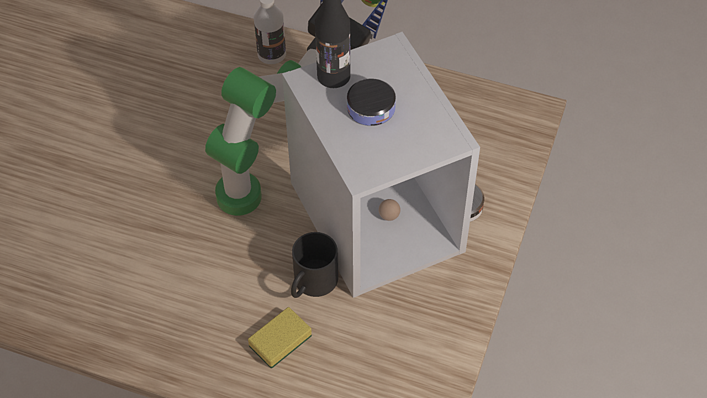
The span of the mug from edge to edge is 0.08 meters.
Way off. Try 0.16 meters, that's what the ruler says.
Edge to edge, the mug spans 0.16 meters.
